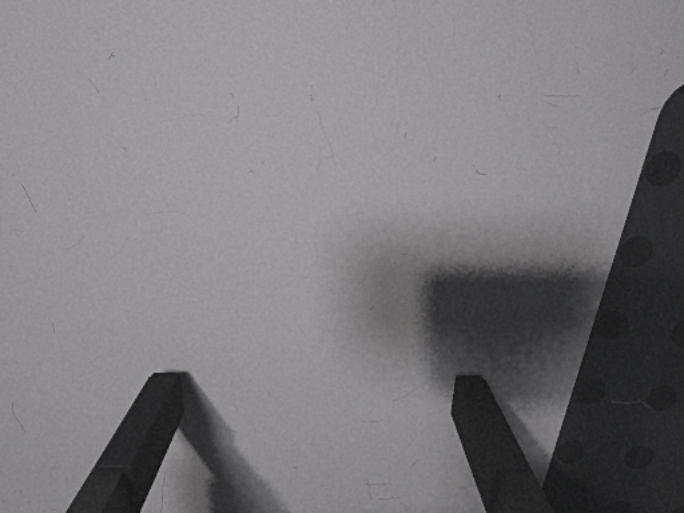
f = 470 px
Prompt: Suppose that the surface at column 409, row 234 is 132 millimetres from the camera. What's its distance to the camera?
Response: 132 millimetres

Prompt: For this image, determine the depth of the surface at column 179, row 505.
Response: 163 millimetres

